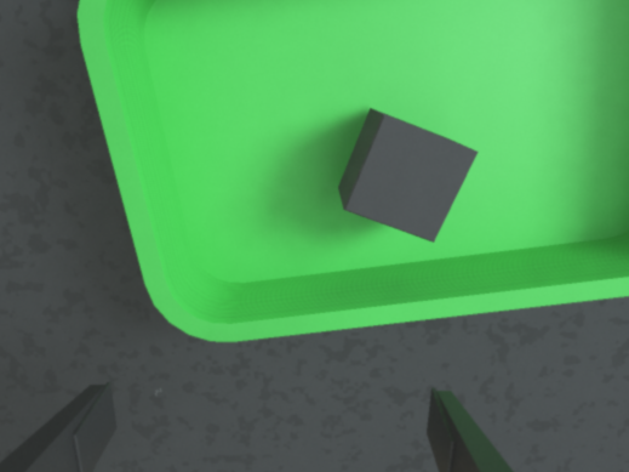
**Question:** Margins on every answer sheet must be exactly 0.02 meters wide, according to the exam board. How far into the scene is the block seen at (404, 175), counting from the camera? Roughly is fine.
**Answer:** 0.15 meters

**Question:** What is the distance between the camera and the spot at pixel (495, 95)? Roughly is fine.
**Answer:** 0.18 meters

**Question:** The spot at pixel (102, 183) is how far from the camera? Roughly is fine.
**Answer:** 0.2 meters

